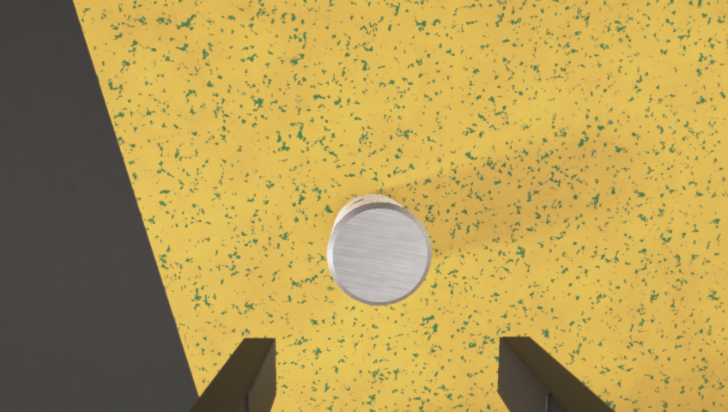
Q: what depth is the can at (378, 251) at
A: About 0.283 m
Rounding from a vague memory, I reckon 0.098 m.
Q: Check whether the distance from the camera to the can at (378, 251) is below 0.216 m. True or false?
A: False
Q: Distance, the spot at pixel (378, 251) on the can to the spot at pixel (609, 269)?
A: About 0.264 m
